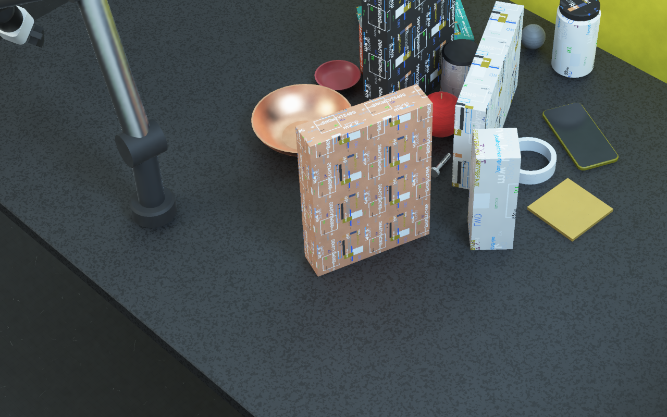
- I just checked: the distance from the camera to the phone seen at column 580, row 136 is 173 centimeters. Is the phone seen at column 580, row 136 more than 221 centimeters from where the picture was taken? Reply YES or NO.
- NO
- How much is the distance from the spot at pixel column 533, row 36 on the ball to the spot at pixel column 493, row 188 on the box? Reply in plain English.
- It comes to 39 centimeters.
